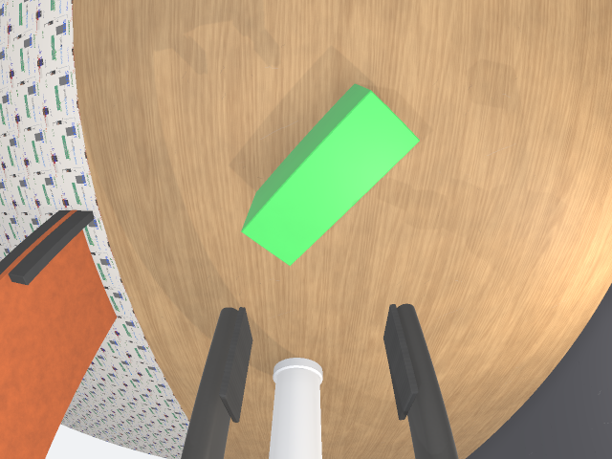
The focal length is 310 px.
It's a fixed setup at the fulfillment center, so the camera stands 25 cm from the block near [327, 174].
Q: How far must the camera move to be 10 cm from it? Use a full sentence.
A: It works out to 15 cm.
